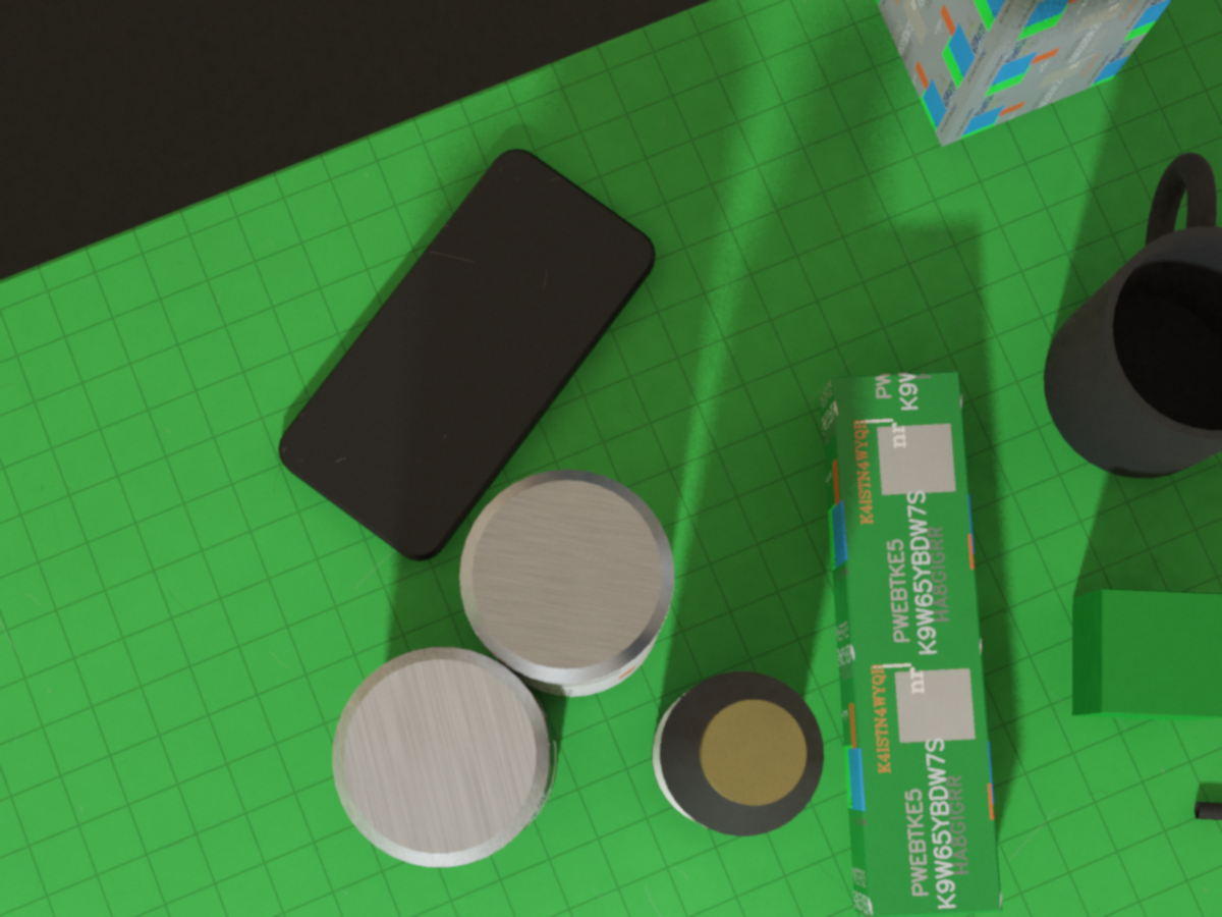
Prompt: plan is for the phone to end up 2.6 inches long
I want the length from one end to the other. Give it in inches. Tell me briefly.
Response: Around 5.9 inches long.

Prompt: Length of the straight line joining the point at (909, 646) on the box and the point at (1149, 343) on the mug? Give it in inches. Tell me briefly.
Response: 6.1 inches or so.

